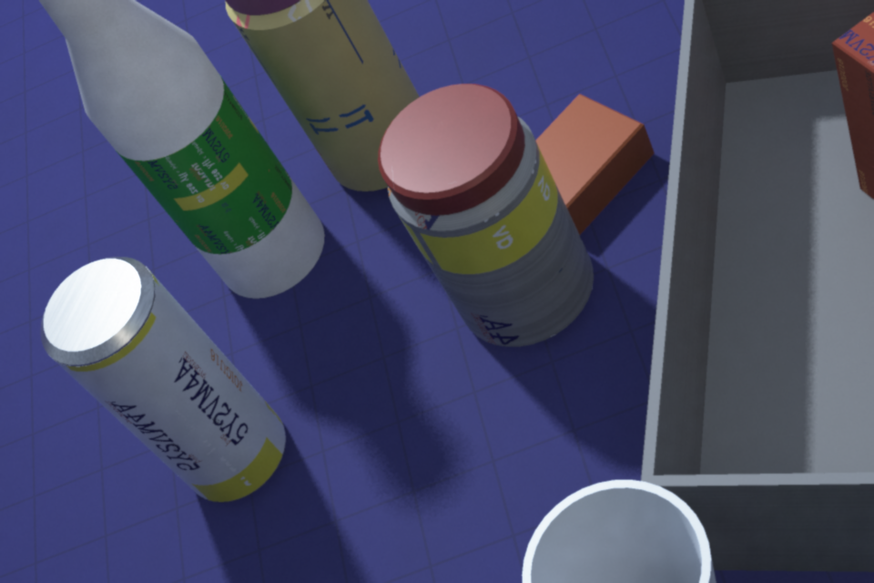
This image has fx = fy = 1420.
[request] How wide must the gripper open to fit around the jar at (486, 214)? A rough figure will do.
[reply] Roughly 6 cm
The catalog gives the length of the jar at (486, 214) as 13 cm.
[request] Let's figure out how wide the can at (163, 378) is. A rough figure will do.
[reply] Roughly 5 cm
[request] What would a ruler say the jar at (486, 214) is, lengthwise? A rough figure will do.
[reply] 13 cm
